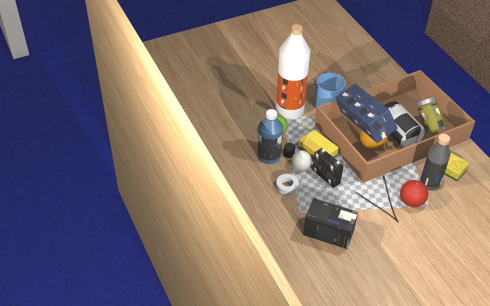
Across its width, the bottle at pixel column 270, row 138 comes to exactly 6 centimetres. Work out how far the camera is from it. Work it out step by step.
Real size ≈ 6.0 cm, as given
Endpoints: (258, 135), (282, 137)
Size in the image = √((282 - 258)² + (137 - 135)²) = 24 px
Focal length ≈ 700 px
Distance = focal length · real size / size in the image = 700 · 6.0 / 24 = 175.0 cm
